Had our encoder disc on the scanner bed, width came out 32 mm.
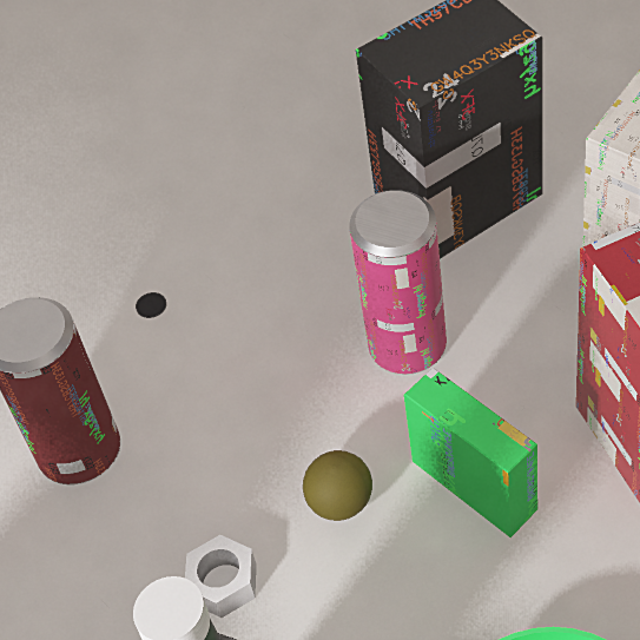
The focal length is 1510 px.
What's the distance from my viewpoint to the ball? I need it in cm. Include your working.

Physical size ≈ 4.1 cm
Opposite edges: (303, 485), (371, 485)
Size in the image = 371 − 303 = 68 px
Depth = focal length × physical size / size in the image = 1510 × 4.1 / 68 = 91.0 cm
